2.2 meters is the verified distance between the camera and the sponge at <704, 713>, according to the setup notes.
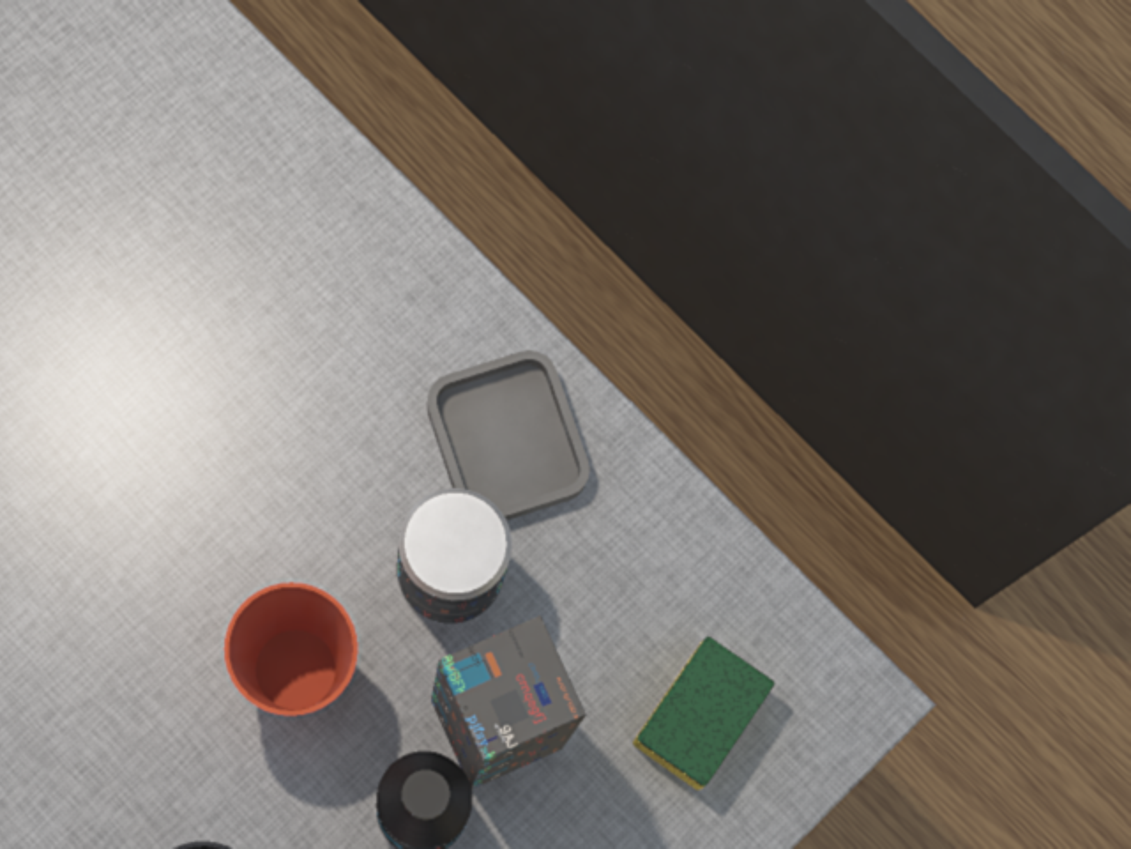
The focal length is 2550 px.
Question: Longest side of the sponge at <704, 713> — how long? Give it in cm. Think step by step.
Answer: Depth = 220.0 cm (given)
Endpoints: (667, 767), (742, 658)
Size in the image = √((742 - 667)² + (767 - 658)²) = 132 px
Actual size = depth × size in the image / focal length = 220.0 × 132 / 2550 = 11.4 cm
